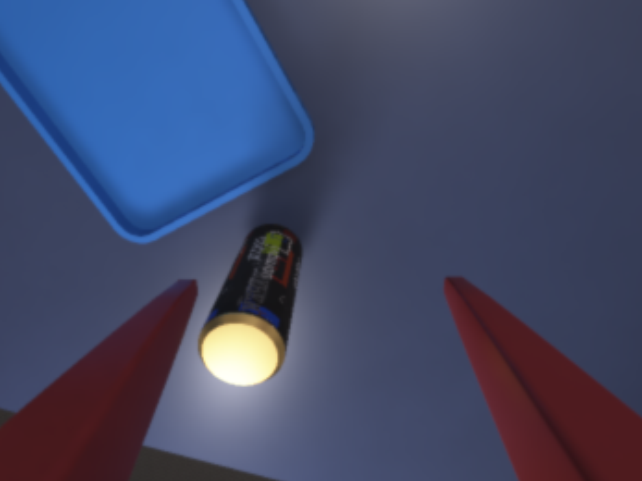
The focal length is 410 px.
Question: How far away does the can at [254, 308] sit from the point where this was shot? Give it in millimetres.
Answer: around 245 millimeters

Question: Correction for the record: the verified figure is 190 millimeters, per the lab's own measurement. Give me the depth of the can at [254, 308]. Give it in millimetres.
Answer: 190 millimeters

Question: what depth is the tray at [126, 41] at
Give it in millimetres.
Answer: around 225 millimeters

